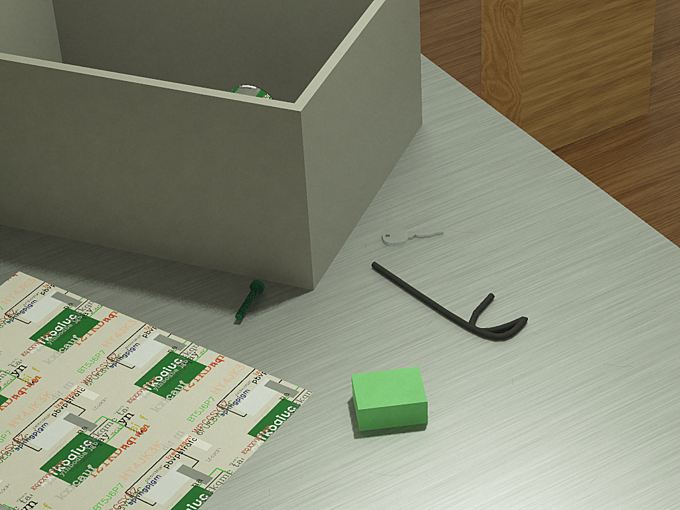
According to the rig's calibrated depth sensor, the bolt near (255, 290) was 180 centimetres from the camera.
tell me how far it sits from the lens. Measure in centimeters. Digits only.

180

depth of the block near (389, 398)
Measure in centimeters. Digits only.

163

